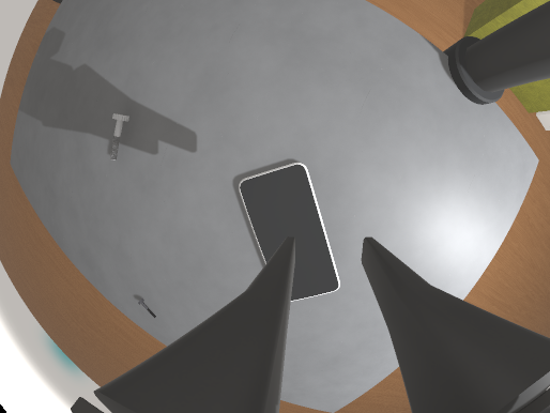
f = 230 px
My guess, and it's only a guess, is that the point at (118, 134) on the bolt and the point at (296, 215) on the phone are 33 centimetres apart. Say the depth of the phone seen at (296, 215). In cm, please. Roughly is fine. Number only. 24
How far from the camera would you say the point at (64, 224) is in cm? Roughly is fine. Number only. 32
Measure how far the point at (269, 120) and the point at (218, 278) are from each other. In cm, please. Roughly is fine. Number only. 20
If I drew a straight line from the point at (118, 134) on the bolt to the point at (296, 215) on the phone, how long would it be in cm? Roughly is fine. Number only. 25
